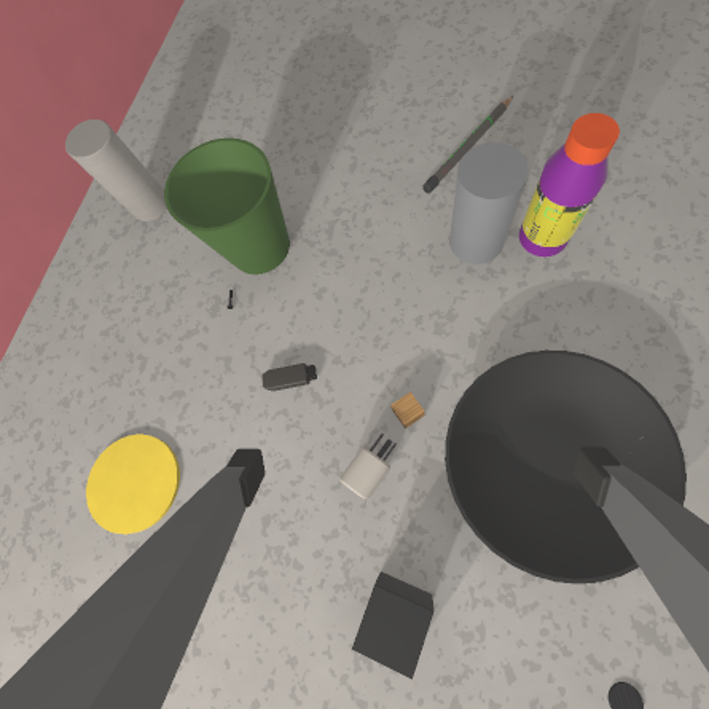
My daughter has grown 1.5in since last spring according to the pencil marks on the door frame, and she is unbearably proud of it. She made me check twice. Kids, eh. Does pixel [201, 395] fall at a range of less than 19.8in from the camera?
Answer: Yep
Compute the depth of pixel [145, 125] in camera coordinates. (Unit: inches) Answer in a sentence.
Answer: Pixel [145, 125] sits 19.4in from the camera.
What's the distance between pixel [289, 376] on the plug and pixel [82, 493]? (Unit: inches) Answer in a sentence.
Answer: A straight line from pixel [289, 376] on the plug to pixel [82, 493] would be 8.4in long.
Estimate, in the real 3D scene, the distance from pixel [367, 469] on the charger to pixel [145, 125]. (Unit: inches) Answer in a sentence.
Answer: The distance from pixel [367, 469] on the charger to pixel [145, 125] is 19.2in.
